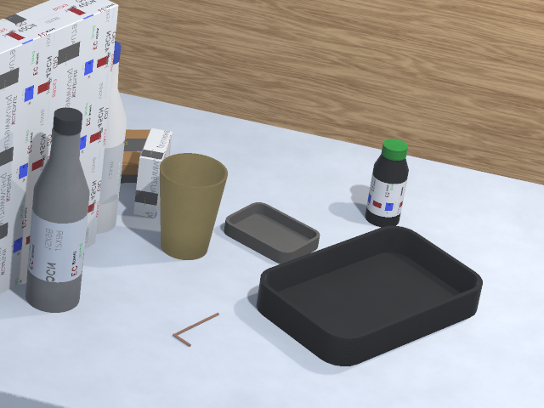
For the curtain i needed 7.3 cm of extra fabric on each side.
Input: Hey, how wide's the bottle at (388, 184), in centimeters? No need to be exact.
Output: 4
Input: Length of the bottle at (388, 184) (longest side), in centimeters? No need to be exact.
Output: 11
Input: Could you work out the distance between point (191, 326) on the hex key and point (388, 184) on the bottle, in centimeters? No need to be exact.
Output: 35
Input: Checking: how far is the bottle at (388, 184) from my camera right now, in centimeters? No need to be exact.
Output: 237
